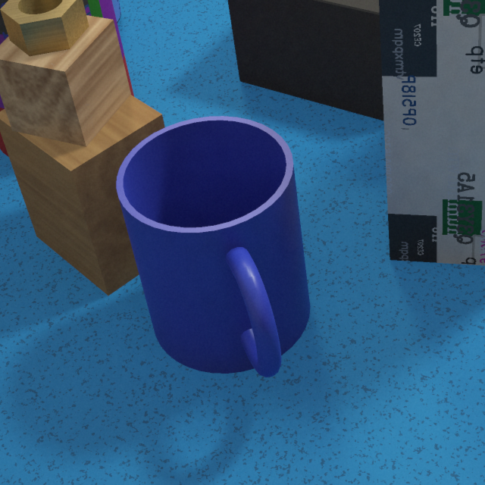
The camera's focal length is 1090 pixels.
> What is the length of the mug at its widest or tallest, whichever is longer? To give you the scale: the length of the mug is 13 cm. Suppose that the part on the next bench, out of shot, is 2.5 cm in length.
13 cm.
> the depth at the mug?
About 50.2 cm.
